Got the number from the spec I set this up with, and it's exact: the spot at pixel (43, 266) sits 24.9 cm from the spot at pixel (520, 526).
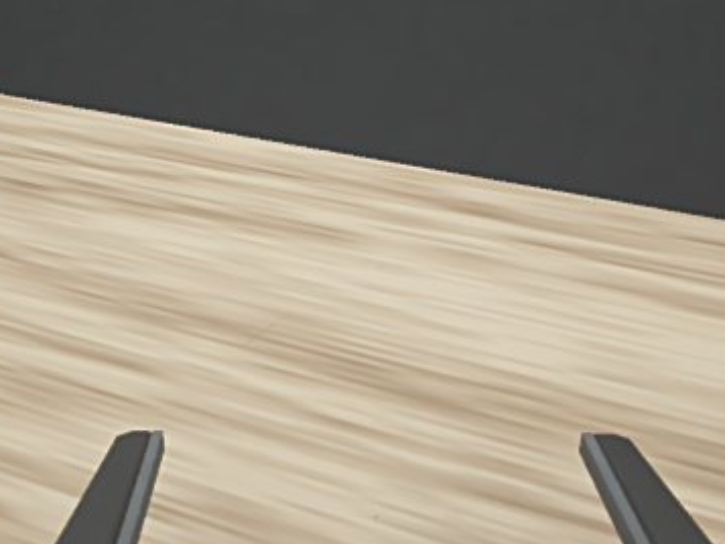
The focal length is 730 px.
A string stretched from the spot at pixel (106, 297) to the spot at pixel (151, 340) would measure 3.5 cm.
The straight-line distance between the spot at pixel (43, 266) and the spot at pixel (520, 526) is 24.9 cm.
